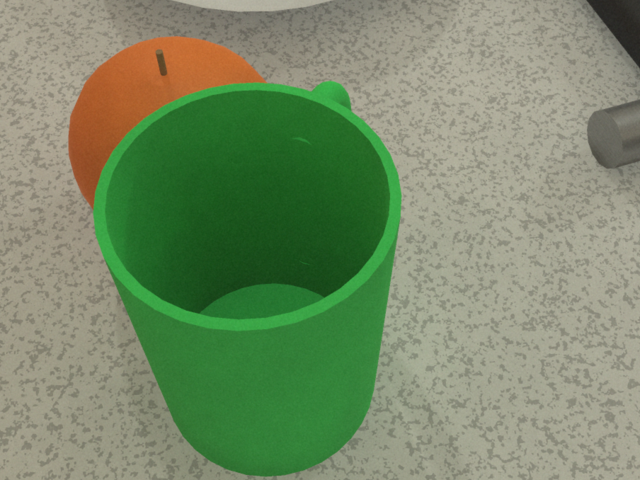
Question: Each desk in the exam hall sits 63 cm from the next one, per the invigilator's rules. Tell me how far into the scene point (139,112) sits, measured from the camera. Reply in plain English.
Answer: Along the camera's viewing axis, point (139,112) is 27.2 cm out.

